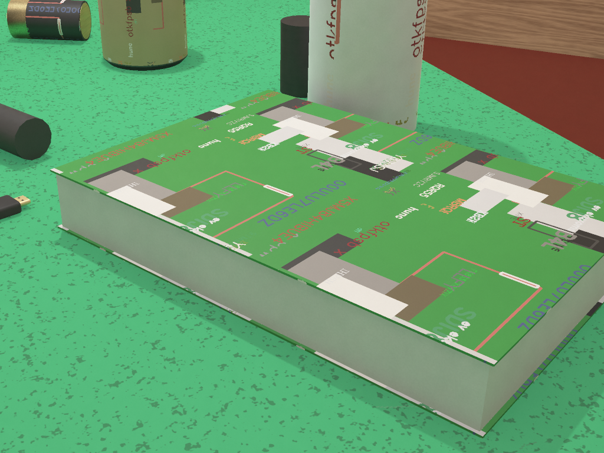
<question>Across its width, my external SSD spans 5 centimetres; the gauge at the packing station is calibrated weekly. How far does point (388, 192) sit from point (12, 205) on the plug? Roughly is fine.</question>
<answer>Looks like 19 centimetres.</answer>
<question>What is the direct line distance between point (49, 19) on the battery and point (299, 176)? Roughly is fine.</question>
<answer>My estimate is 38 centimetres.</answer>
